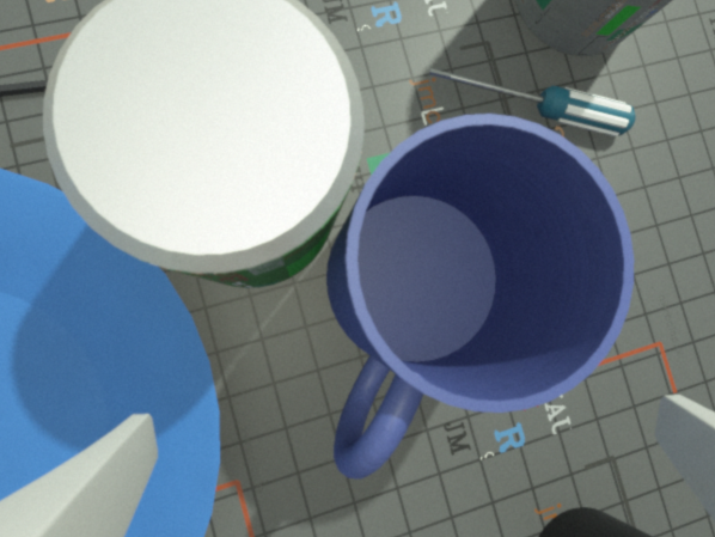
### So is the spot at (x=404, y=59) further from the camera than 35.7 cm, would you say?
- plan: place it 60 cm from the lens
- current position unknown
Nope.

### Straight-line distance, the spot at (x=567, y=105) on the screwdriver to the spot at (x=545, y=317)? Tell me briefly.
They're about 11.1 cm apart.

